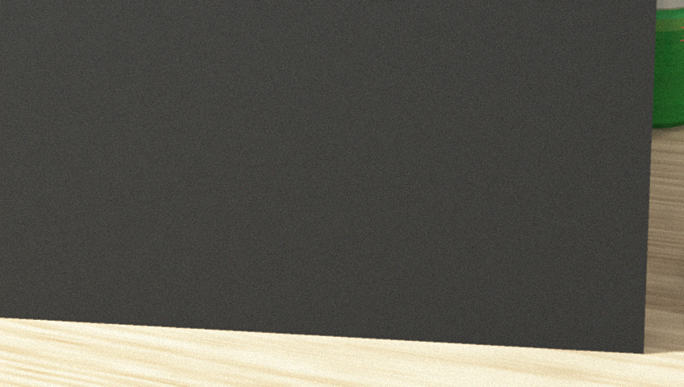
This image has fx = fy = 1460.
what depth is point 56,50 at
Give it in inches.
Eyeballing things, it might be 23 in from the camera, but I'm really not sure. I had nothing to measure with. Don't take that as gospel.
Around 30.1 in.
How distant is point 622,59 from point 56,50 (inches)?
Around 11.4 in.
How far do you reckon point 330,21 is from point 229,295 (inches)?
Around 6.7 in.
